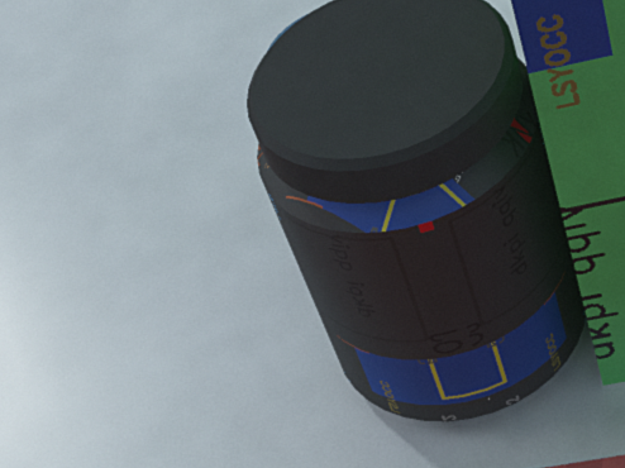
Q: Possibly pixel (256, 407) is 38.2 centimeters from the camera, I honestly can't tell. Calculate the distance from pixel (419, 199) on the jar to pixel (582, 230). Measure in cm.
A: Between pixel (419, 199) on the jar and pixel (582, 230), the distance is 4.3 centimeters.
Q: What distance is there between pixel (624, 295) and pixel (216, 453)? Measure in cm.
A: As the crow flies, pixel (624, 295) to pixel (216, 453) is 12.7 centimeters.
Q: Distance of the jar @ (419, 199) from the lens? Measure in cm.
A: The depth of the jar @ (419, 199) is 38.1 centimeters.
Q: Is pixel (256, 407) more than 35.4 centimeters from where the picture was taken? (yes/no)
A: yes
